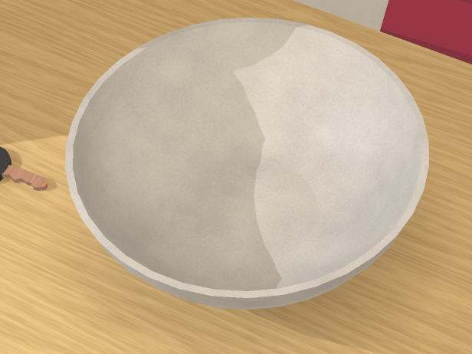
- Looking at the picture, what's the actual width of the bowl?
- 147 mm
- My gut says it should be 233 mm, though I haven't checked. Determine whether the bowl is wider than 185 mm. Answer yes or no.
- no
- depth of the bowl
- 462 mm
